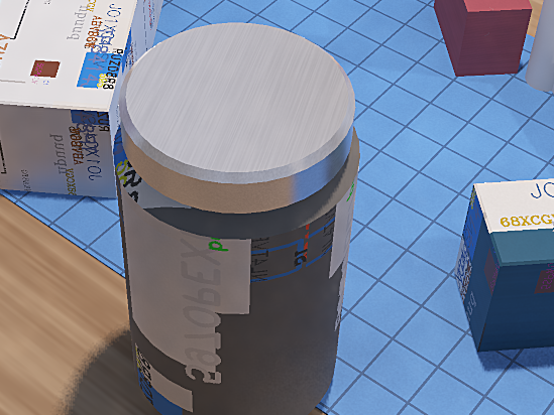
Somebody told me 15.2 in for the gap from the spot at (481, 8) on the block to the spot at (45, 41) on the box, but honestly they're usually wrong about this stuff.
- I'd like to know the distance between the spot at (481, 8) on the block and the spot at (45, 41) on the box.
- ~6.9 in
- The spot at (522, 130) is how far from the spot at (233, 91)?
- ~8.1 in
